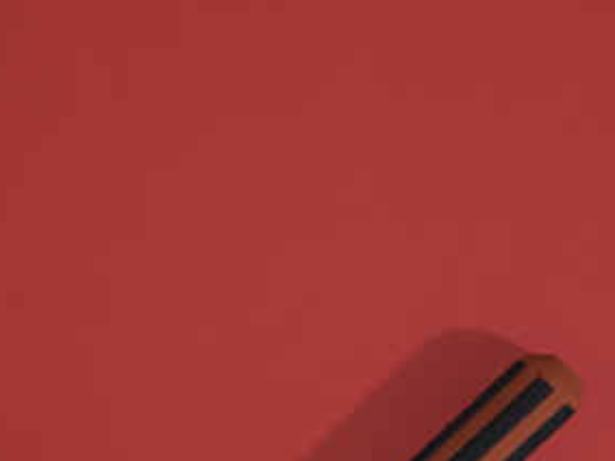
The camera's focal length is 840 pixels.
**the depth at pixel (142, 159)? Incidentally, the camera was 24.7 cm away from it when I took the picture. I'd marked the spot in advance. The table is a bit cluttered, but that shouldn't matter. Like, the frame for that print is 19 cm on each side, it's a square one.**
24.7 cm.

